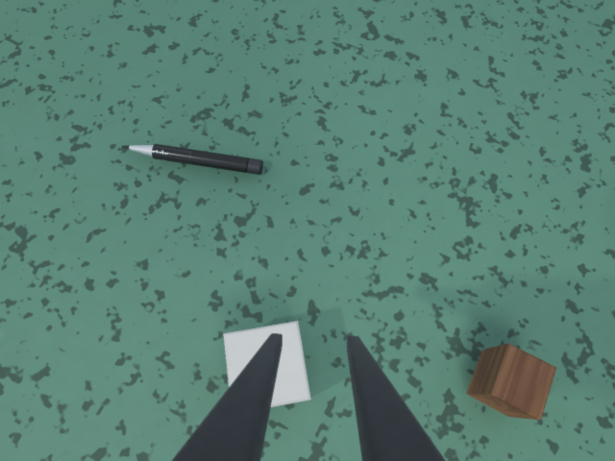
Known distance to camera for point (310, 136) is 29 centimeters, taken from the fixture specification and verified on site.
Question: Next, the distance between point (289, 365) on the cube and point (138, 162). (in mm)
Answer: Around 168mm.

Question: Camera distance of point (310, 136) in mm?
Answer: 290mm.

